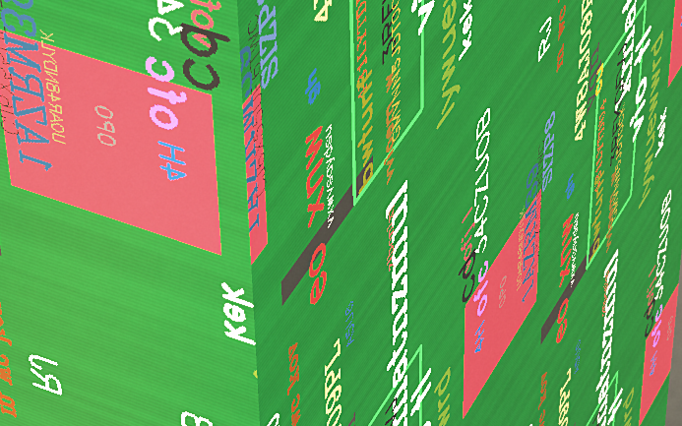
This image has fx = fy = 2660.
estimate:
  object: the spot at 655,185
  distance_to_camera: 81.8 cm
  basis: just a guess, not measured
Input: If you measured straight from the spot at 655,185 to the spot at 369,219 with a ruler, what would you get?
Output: 16 cm
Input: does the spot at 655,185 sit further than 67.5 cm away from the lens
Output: nope
